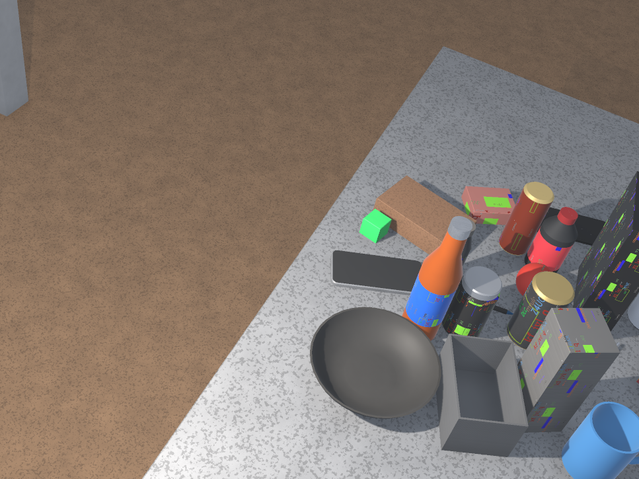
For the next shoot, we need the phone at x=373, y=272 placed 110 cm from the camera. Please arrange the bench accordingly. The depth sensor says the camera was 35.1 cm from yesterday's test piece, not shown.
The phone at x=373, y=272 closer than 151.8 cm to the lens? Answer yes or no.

yes

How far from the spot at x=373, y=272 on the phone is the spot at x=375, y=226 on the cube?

approximately 8.5 cm

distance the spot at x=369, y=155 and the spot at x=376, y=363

approximately 48.7 cm

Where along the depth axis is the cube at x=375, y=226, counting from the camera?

approximately 131.6 cm

